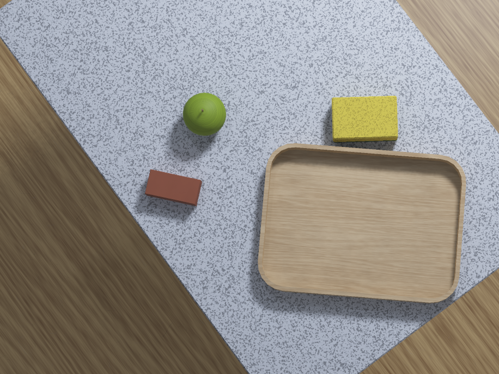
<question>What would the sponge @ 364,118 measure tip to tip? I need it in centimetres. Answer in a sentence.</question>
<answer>The true length of the sponge @ 364,118, not its pixel size, is 10cm.</answer>
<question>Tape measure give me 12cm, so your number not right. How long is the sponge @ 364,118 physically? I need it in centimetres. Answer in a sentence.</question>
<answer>Along its longest axis, the sponge @ 364,118 measures 12cm.</answer>
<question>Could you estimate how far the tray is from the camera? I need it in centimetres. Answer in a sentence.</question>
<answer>Measured from the camera, the tray is 306cm away.</answer>
